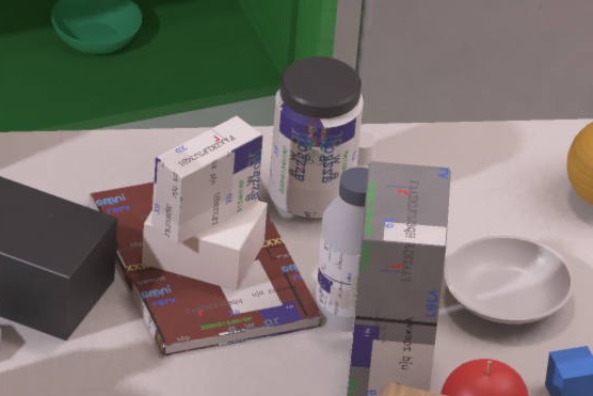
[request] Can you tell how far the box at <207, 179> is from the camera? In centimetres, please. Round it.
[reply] ~340 cm.
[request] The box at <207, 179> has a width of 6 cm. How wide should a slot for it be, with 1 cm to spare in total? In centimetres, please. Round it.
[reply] 7 cm.
